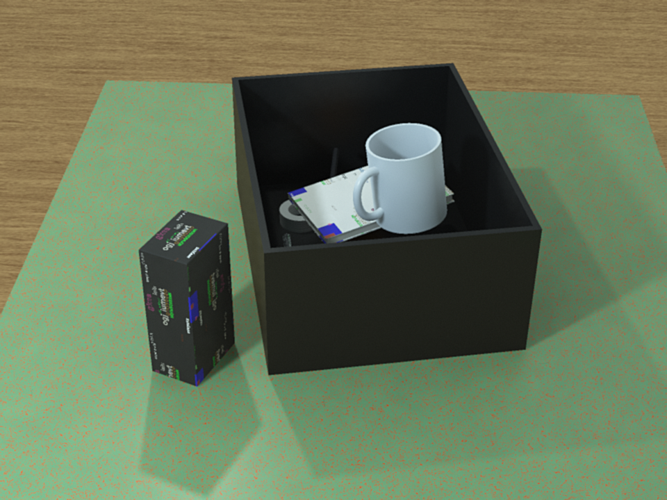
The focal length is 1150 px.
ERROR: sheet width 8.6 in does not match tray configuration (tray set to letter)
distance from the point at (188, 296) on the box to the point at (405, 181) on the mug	11.1 in
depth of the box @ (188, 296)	47.4 in
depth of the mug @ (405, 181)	51.1 in
